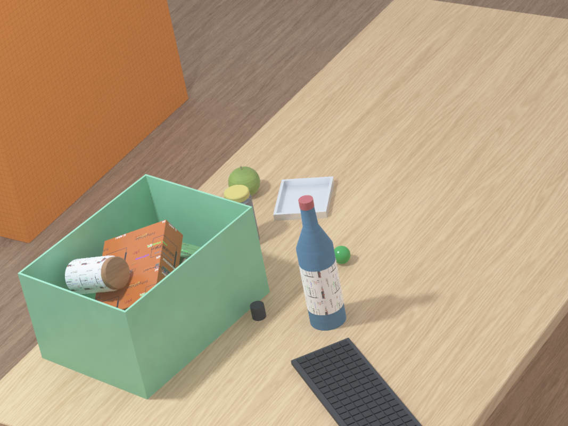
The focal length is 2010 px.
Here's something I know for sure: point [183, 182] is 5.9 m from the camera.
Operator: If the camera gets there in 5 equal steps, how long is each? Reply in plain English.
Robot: That comes to 1.18 m.
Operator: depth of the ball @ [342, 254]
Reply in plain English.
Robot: The camera is separated from the ball @ [342, 254] by 4.29 m.
